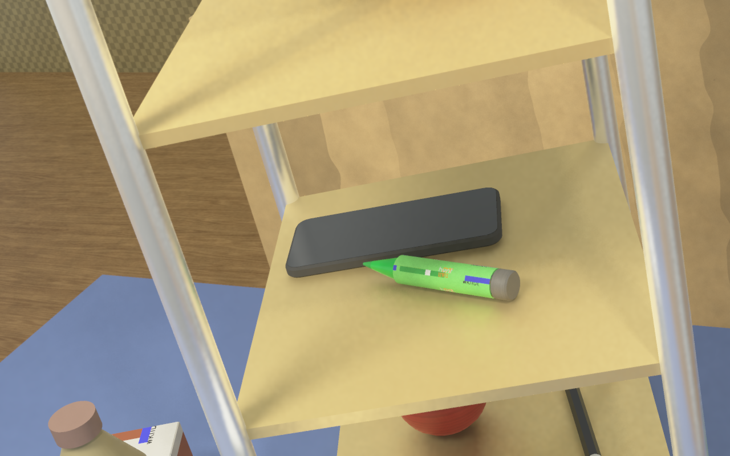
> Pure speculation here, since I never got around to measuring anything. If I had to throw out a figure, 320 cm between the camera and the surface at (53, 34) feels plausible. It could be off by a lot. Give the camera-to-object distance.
528.5 cm.
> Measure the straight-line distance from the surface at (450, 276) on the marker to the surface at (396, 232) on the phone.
8.9 cm.
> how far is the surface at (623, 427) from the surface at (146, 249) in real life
41.7 cm.
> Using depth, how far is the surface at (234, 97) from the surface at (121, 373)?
57.6 cm.
